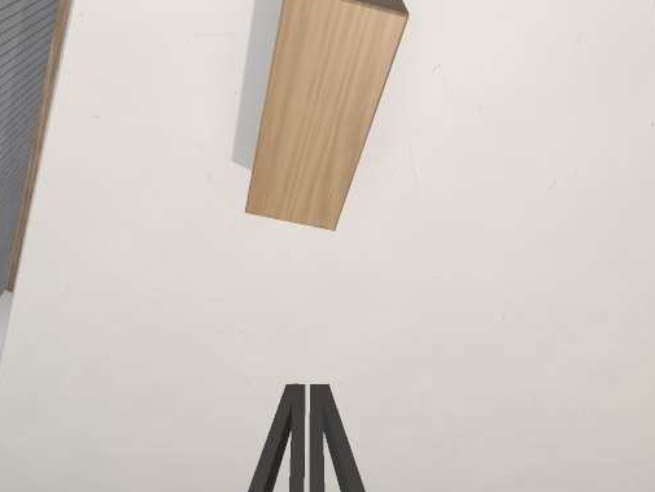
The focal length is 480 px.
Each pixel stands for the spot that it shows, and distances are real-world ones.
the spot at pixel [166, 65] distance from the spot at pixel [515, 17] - 20 centimetres
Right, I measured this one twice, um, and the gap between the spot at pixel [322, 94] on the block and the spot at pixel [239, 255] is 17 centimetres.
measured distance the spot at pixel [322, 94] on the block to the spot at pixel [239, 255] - 17 centimetres
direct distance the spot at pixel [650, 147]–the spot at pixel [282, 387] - 37 centimetres
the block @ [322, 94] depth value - 25 centimetres
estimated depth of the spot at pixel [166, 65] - 29 centimetres
